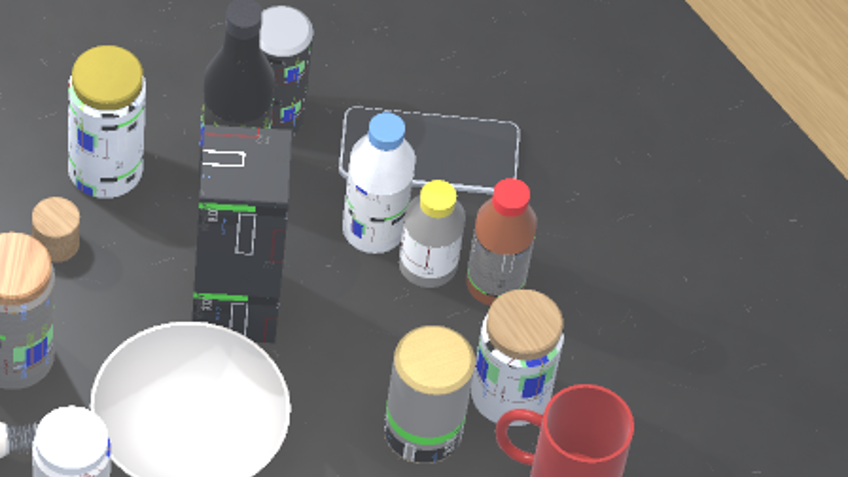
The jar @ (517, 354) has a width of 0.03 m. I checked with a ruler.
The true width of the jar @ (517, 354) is 0.03 m.
